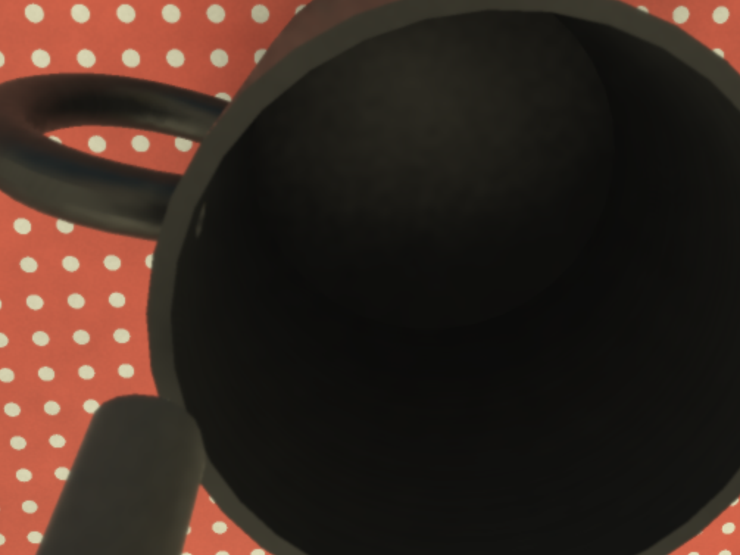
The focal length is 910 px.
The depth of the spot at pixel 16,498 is 9.7 inches.
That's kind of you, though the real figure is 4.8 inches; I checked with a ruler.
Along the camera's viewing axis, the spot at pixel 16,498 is 4.8 inches out.
